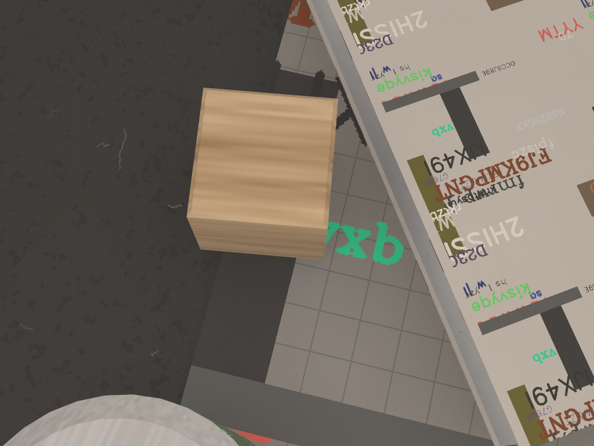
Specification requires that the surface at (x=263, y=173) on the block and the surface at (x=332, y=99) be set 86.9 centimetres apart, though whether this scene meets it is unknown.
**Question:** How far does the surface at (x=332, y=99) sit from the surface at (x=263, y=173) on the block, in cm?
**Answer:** approximately 3.1 centimetres

